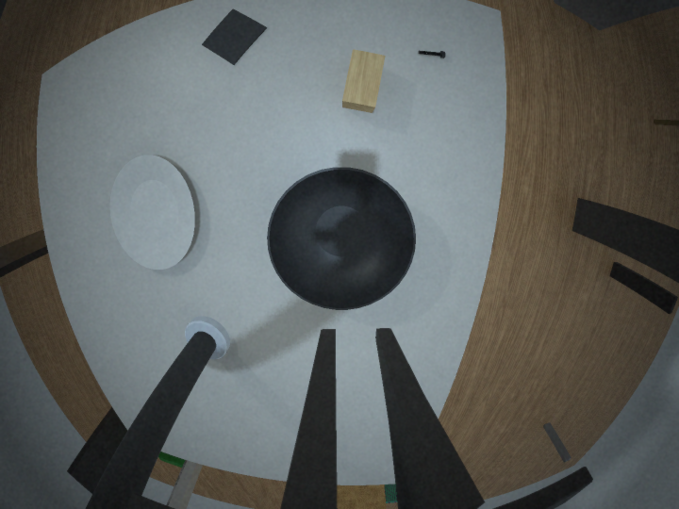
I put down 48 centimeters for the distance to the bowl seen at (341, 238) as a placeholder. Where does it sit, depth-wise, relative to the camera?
39.9 centimeters.
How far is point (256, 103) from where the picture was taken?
33.9 centimeters.
